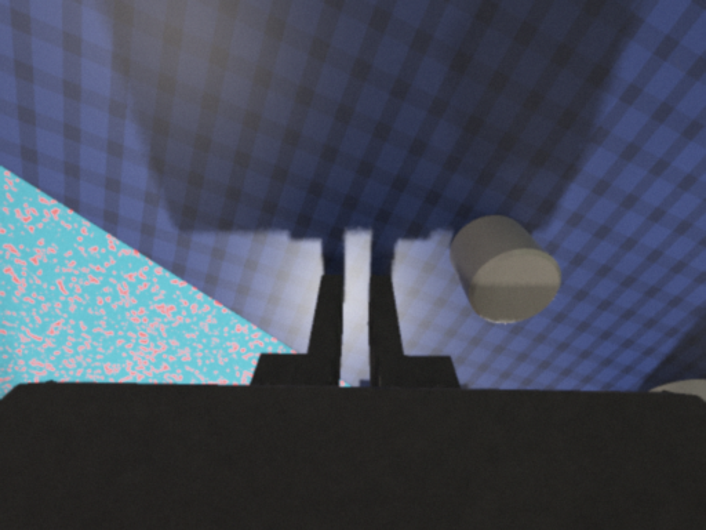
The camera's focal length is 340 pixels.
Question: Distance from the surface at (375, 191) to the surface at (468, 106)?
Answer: About 0.037 m

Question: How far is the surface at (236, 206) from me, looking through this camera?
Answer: About 0.117 m

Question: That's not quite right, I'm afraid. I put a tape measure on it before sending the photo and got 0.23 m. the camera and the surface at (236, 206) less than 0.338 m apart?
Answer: Yes

